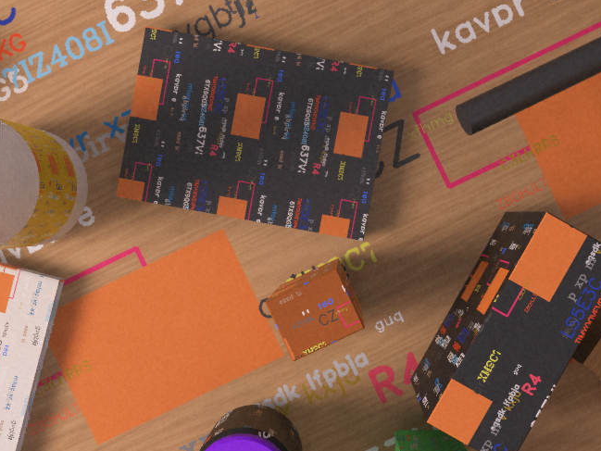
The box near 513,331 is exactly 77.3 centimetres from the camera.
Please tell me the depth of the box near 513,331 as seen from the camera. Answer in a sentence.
It's 77.3 centimetres.

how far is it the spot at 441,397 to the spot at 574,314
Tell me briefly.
Straight line: 9.4 centimetres.

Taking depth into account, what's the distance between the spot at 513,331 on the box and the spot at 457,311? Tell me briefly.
Straight line: 15.4 centimetres.

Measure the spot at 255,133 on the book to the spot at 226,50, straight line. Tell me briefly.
6.4 centimetres

